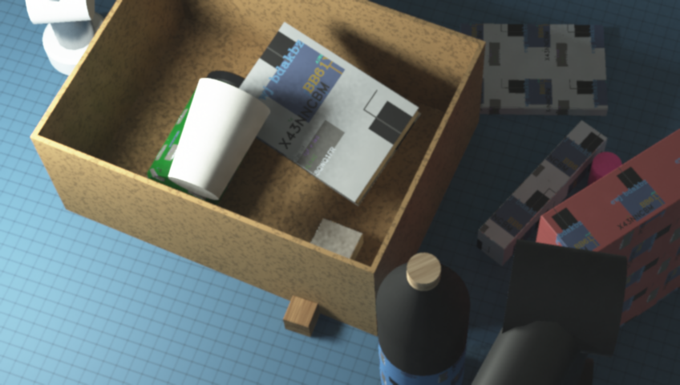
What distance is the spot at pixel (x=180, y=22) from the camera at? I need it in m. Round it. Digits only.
1.7

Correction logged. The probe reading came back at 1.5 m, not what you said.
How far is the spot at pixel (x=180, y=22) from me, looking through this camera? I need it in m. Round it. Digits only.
1.5

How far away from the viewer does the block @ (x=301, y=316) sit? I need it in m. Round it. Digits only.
1.3

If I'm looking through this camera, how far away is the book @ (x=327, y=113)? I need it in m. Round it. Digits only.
1.3

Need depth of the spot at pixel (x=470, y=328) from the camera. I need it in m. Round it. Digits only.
1.3

